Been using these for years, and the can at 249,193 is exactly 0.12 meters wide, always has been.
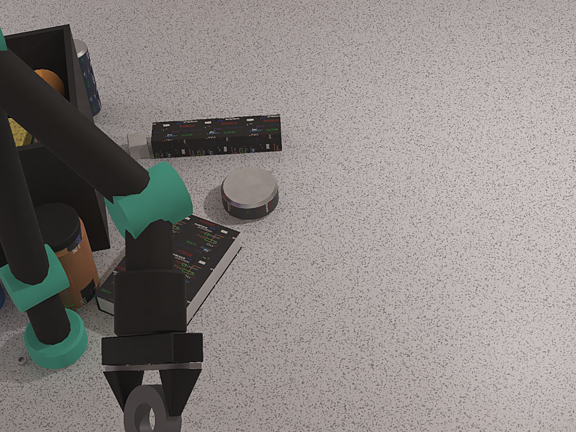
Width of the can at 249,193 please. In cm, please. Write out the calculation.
Actual size = 12.0 cm (from the question)
There's nothing to calculate: the width is 12.0 cm.
